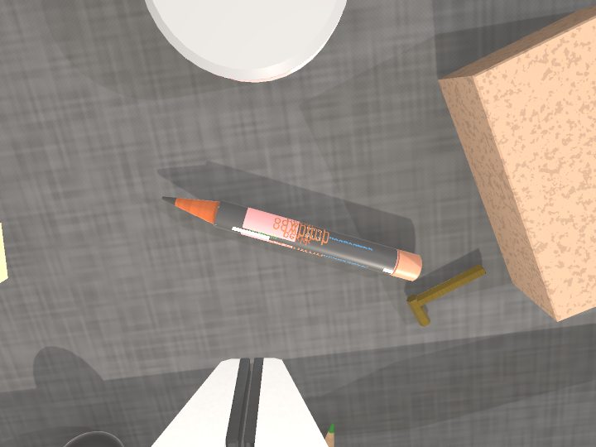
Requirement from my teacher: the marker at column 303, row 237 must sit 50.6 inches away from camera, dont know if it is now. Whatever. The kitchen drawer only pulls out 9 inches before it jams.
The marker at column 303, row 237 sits 8.4 inches from the camera.
